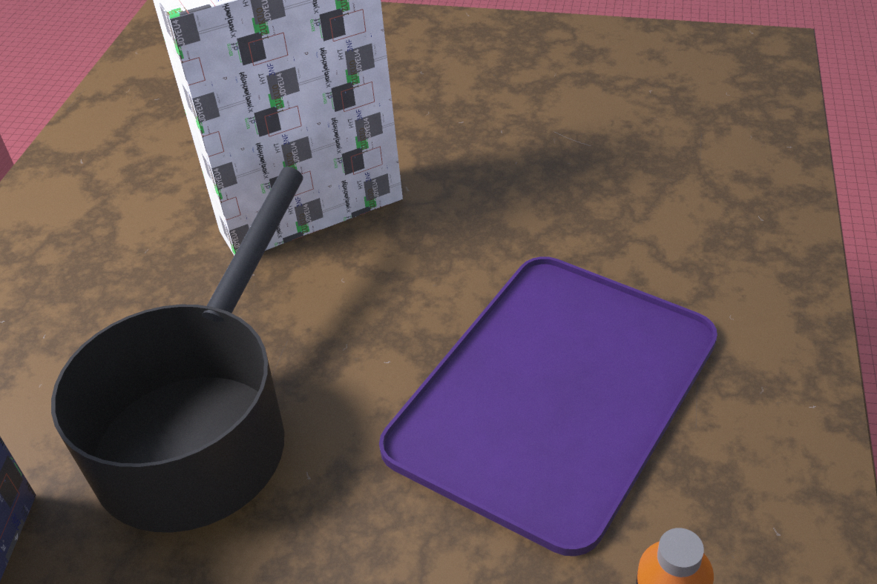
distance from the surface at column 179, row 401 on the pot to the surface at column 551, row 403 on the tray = 33.7 centimeters
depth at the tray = 89.4 centimeters
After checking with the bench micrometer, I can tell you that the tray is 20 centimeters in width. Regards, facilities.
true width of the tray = 20 centimeters
